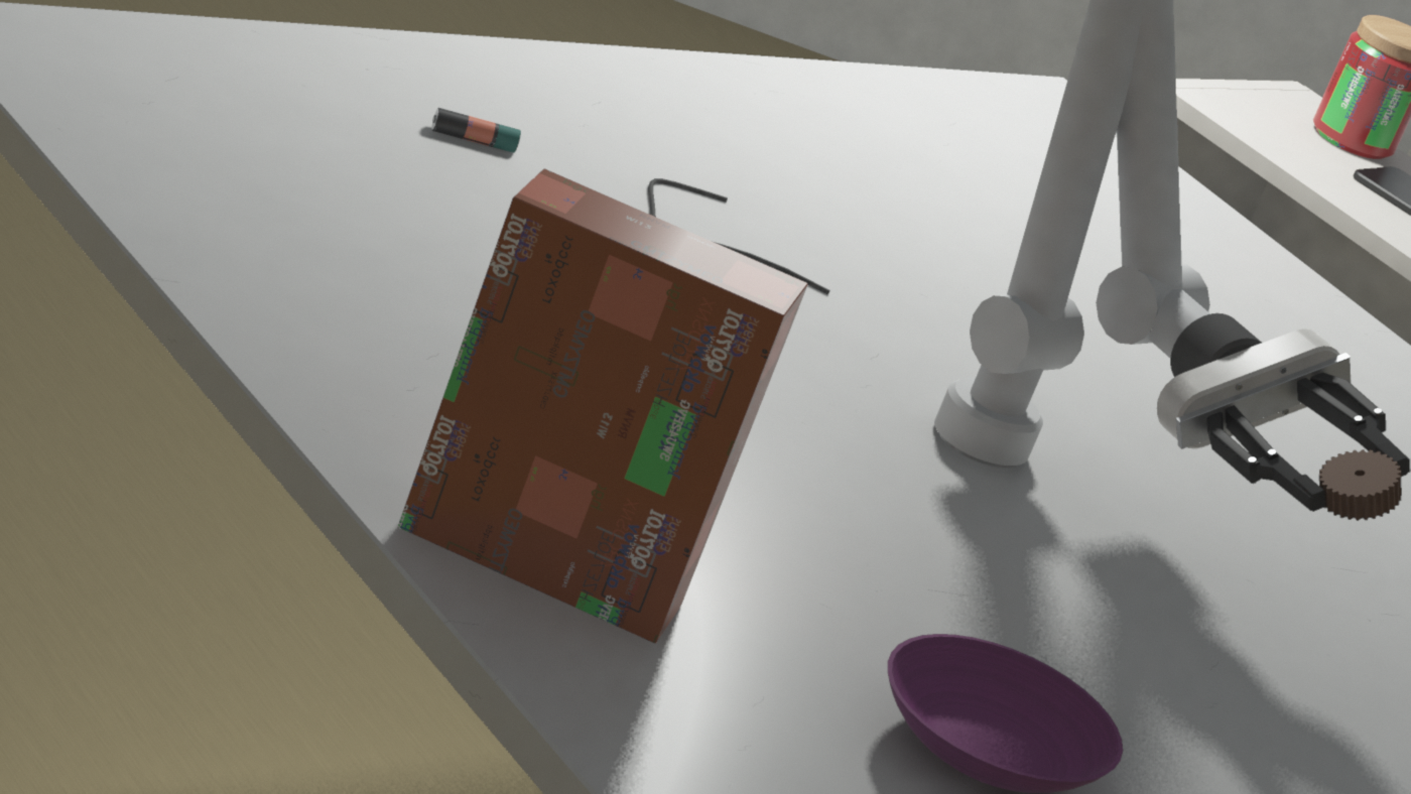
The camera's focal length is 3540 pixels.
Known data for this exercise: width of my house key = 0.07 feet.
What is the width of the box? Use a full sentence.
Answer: The physical width of the box comes out to 0.6 feet.
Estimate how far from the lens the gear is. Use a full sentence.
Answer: The gear is at a depth of 7.4 feet.
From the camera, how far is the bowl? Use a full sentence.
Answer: Along the camera's viewing axis, the bowl is 7 feet out.
